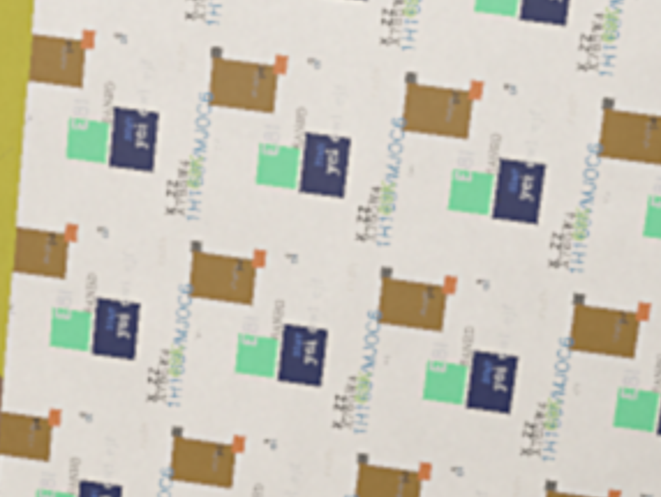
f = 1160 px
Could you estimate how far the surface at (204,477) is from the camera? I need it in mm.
Around 386mm.
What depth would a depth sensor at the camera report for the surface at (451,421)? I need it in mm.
Around 372mm.
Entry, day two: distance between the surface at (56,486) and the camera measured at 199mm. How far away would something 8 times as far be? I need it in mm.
1592mm.
